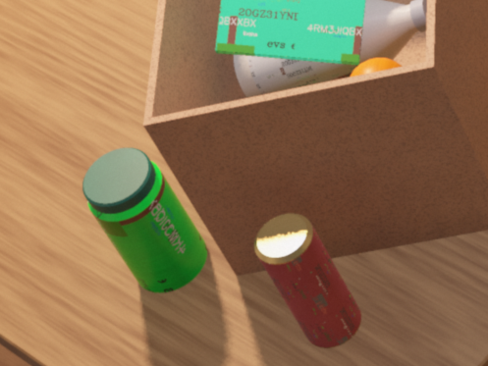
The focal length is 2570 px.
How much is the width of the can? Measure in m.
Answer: 0.05 metres
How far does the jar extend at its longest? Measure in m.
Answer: 0.14 metres
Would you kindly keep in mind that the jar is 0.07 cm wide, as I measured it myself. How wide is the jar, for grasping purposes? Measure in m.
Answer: It looks closer to 0.07 metres, so I'd double-check that 0.07 cm.
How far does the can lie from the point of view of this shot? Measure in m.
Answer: 2.18 metres
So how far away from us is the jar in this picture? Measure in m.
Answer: 2.29 metres
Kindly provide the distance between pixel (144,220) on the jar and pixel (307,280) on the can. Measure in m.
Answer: 0.18 metres
